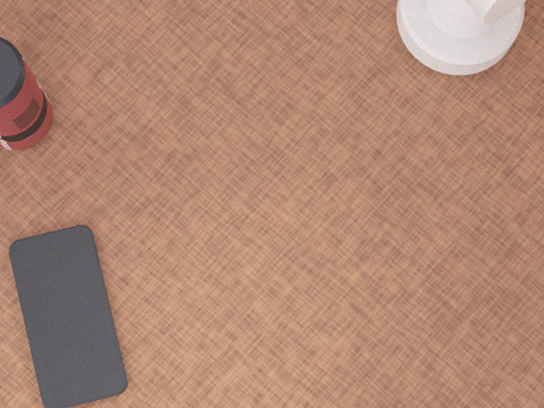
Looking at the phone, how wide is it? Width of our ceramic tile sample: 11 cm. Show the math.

Depth: about 94.1 cm
Endpoints: (25, 327), (110, 307)
Span in pixels = sqrt((110 - 25)^2 + (327 - 307)^2) = 87 px
Focal length: about 1040 px
Real span = depth * span in pixels / focal length = 94.1 * 87 / 1040 = 7.9 cm
